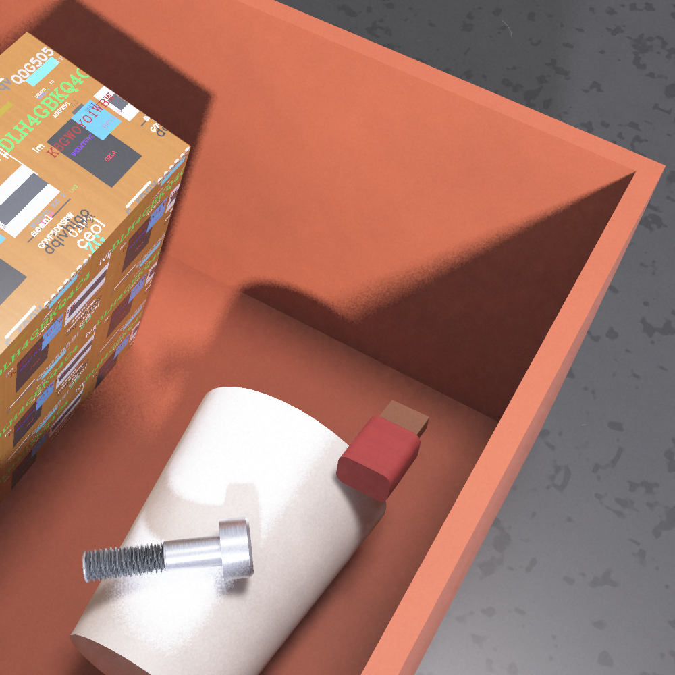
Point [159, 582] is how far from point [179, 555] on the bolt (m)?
It comes to 0.018m.
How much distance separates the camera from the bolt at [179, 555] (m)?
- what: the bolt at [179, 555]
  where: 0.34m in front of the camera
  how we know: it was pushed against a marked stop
0.34m from the camera.
